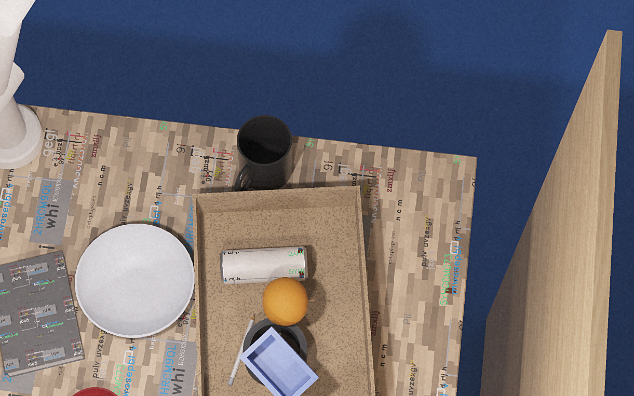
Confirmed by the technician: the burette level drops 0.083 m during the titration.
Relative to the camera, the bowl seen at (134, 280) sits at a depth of 2.23 m.
